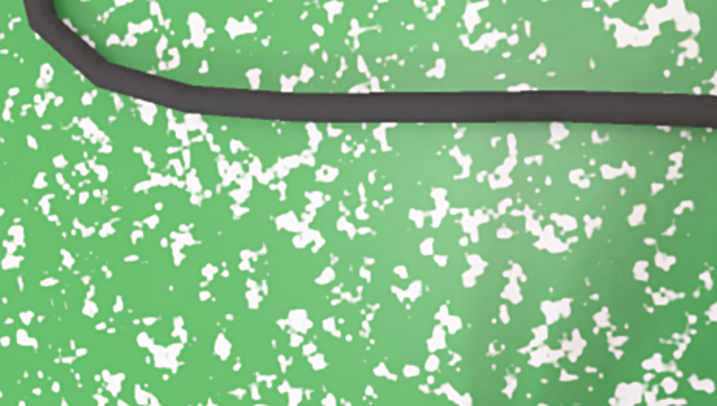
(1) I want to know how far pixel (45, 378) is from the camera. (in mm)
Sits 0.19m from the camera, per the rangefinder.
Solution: The camera is 190 mm from pixel (45, 378).
